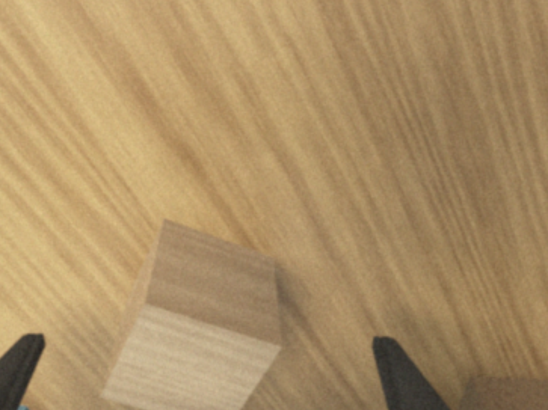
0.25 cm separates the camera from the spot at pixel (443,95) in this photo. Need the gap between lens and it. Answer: Roughly 13.1 cm. The 0.25 cm figure must have the wrong number or unit.
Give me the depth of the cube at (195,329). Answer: 12.2 cm
